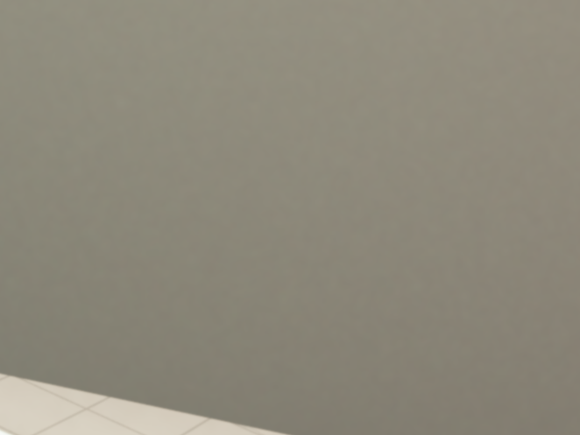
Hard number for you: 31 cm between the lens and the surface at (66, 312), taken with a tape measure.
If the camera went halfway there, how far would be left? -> 15.5 cm
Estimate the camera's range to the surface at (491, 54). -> 28.9 cm
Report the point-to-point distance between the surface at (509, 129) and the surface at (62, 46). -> 11.1 cm
